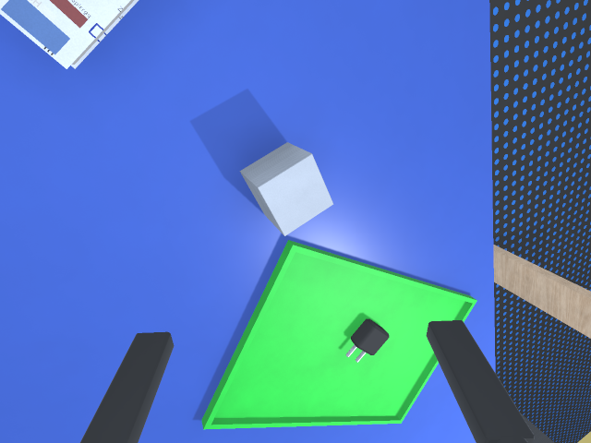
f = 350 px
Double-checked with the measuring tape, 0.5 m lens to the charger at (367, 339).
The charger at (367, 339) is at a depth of 0.5 m.
